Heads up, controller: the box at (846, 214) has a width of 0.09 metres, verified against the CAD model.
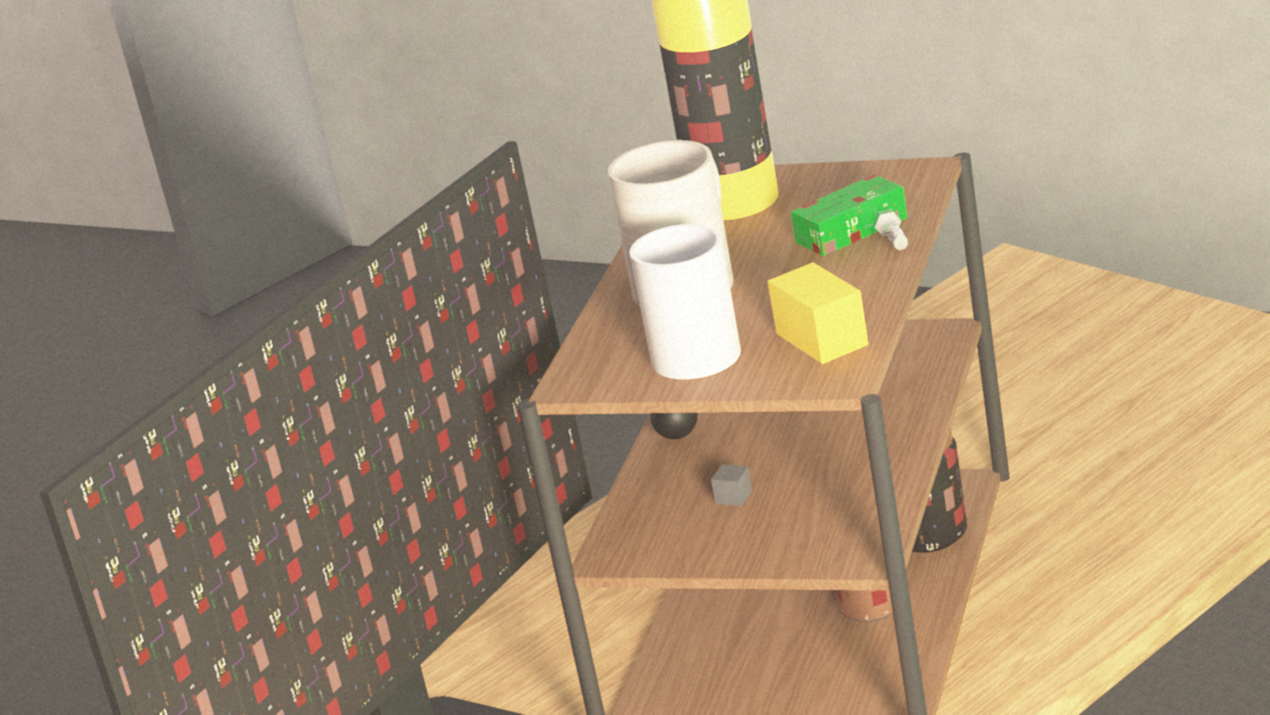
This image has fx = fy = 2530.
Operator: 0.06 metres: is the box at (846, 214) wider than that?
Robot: Yep.
